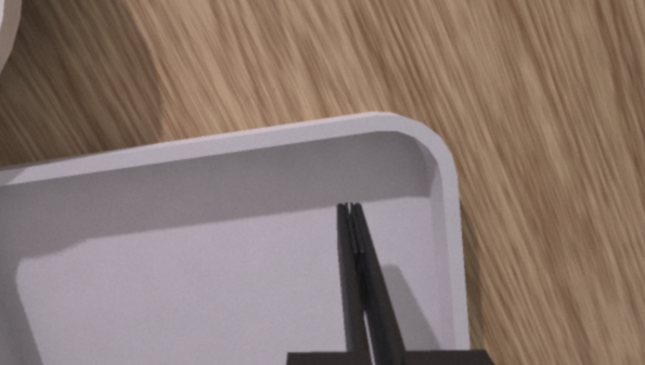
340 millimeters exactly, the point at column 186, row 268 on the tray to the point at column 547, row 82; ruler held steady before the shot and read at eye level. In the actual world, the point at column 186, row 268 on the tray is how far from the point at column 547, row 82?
340 millimeters
